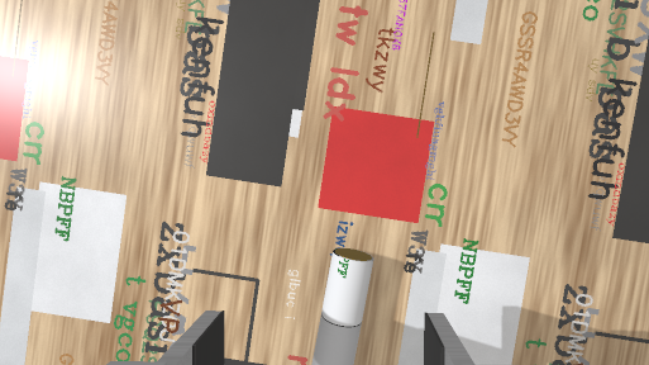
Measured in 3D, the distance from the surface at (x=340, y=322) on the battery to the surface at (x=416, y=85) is 0.12 metres.
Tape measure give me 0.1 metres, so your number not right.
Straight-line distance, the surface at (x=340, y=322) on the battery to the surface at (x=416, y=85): 0.1 metres.
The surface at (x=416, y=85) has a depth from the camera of 0.15 metres.
